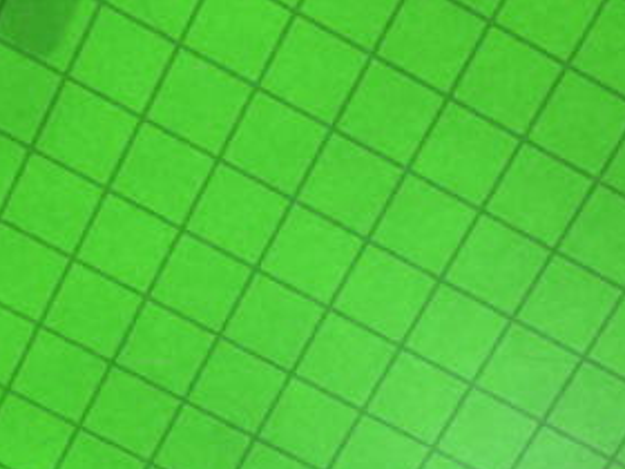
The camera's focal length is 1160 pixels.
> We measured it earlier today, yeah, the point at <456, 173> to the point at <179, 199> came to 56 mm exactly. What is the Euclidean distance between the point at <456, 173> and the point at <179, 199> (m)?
0.056
